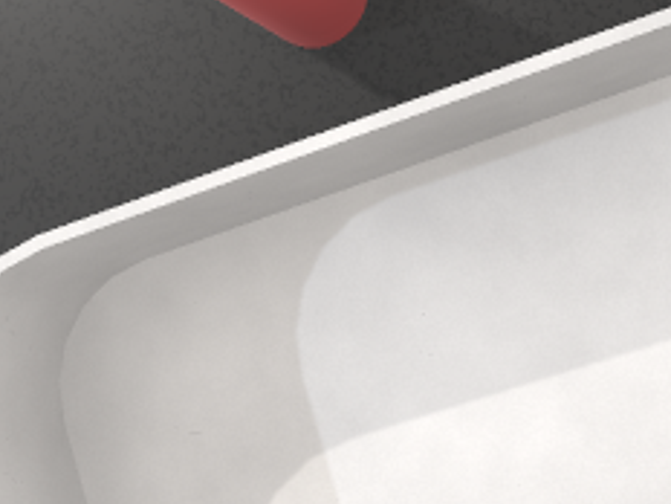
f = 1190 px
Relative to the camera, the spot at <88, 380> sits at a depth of 34cm.
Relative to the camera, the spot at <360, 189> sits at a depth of 31.5cm.
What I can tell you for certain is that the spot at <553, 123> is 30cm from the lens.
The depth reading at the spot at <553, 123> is 30cm.
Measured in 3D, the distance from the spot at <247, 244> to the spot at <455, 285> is 5.8cm.
